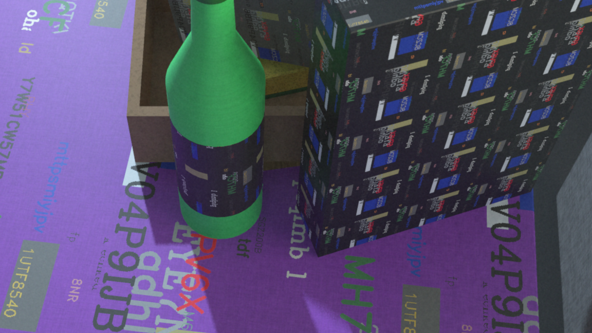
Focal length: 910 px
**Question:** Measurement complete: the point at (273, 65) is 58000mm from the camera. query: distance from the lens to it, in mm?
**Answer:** That 58000mm doesn't fit this picture. I'd estimate 889mm.

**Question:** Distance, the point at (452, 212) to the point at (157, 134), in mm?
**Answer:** 282mm

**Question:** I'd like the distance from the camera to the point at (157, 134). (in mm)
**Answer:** 830mm

